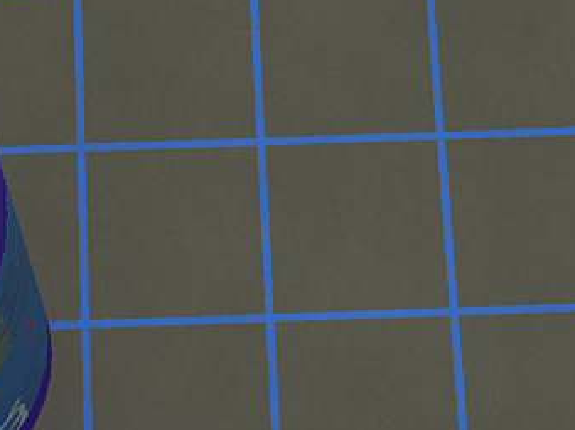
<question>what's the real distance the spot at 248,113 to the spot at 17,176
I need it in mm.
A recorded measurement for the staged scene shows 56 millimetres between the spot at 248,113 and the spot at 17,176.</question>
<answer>56 millimetres</answer>
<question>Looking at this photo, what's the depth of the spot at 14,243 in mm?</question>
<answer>approximately 314 millimetres</answer>
